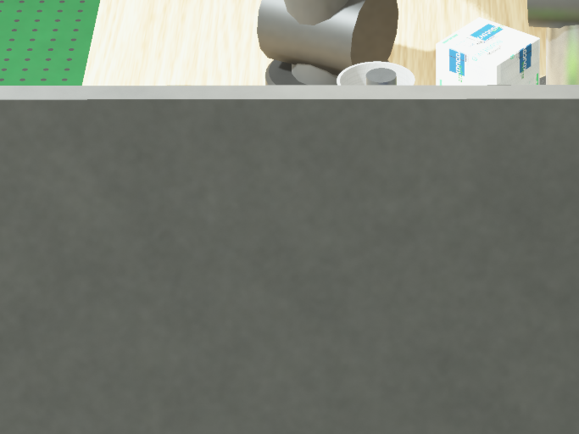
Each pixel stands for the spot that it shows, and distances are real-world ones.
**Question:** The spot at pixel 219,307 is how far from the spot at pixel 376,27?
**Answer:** 1.09m

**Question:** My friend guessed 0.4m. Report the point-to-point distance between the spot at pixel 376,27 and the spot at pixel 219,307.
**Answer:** 1.09m

